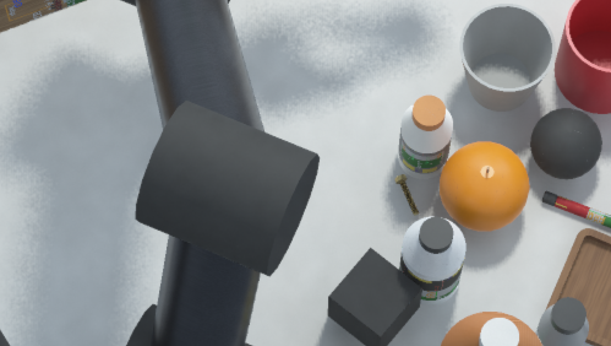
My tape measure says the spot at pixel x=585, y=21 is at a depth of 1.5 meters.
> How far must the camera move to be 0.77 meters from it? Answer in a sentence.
It works out to 0.73 meters.
